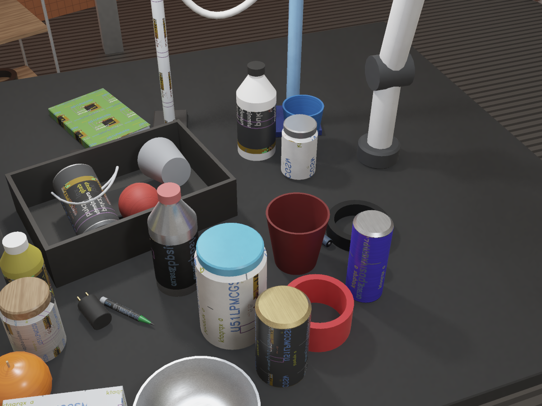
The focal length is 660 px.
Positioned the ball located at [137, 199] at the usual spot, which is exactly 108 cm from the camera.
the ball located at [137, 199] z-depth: 108 cm.
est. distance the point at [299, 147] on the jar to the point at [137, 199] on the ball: 30 cm.
